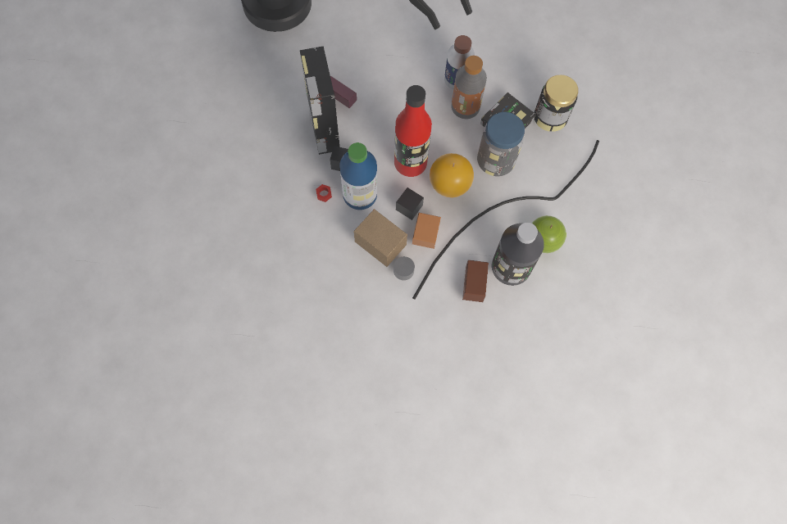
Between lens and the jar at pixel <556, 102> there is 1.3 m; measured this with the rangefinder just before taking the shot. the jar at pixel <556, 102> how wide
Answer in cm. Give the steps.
Distance = 130.0 cm (from the question)
Endpoints: (540, 96), (572, 109)
Apparent size = √((572 - 540)² + (109 - 96)²) = 35 px
Focal length ≈ 790 px
Real size = distance × apparent size / focal length = 130.0 × 35 / 790 = 5.8 cm
